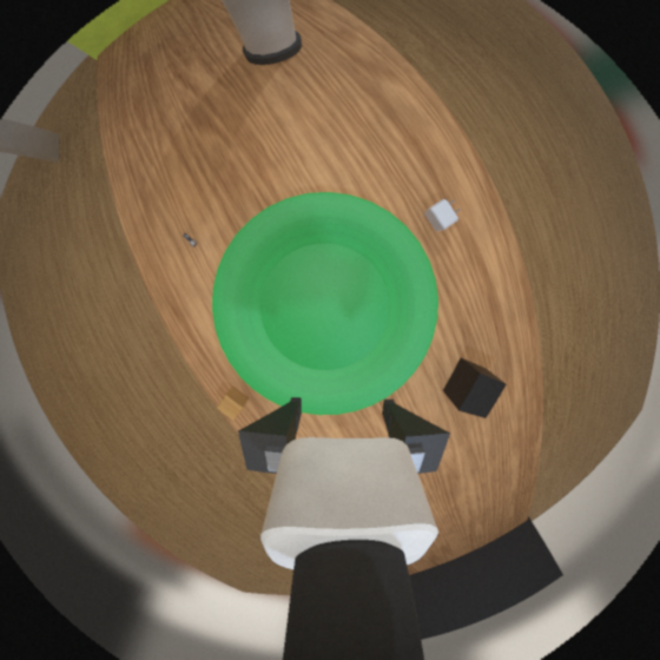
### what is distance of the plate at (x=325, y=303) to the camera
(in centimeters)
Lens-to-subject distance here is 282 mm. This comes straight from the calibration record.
28.2 centimetres

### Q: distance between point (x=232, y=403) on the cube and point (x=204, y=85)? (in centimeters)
48.3 centimetres

